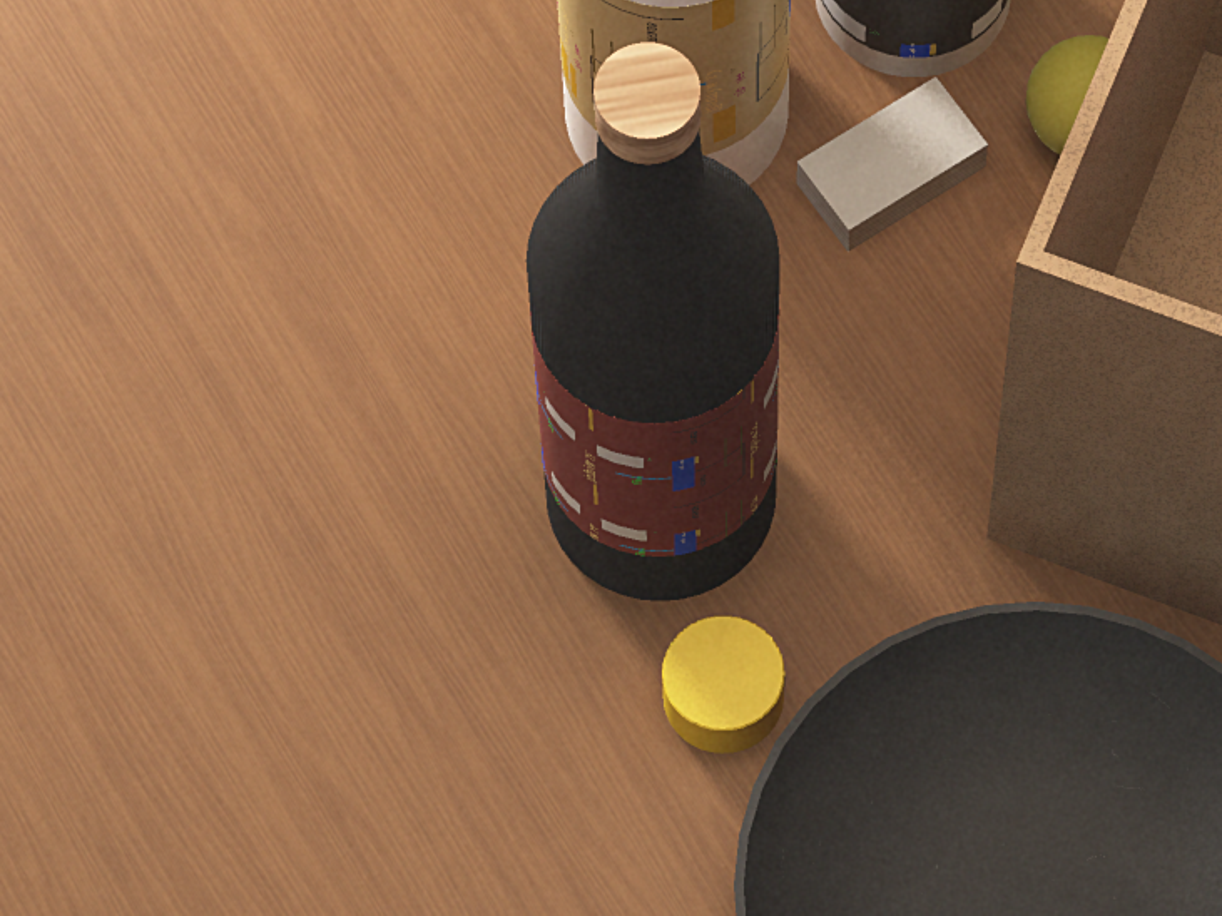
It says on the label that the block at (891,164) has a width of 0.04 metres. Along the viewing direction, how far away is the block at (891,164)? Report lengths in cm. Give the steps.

Physical size = 4.0 cm (as stated)
Opposite edges: (865, 121), (919, 208)
Size in the image = sqrt((919 - 865)^2 + (208 - 121)^2) = 102 px
Focal length: about 5620 px
Distance from the camera = focal length * physical size / size in the image = 5620 * 4.0 / 102 = 220.4 cm
